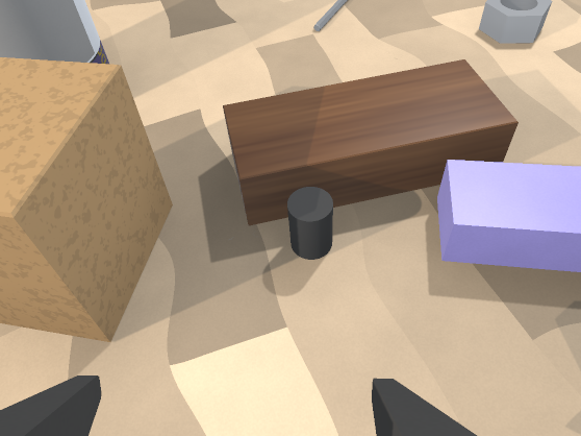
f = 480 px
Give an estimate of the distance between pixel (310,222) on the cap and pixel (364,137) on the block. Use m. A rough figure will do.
About 0.05 metres.
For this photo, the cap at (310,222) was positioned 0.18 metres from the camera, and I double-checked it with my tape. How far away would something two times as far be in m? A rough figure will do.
0.36 metres.
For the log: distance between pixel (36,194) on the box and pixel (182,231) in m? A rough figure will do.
About 0.09 metres.
